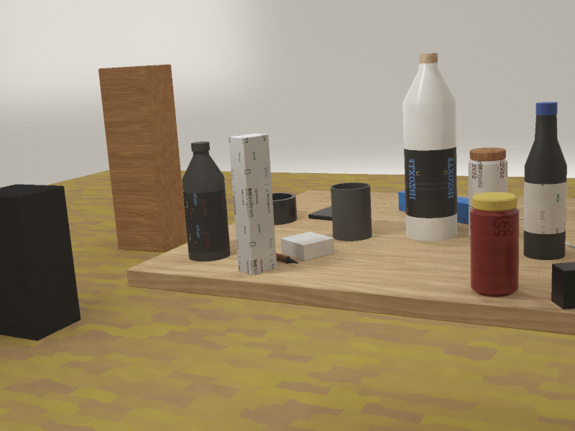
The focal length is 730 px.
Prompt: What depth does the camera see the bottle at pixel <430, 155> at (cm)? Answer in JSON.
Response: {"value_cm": 119.8}

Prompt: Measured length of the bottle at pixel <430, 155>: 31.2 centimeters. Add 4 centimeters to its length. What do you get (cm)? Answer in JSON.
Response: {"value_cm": 35.2}

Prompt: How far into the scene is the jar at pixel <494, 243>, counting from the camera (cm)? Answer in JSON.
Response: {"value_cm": 91.6}

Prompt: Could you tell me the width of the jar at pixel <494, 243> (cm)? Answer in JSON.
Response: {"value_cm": 5.9}

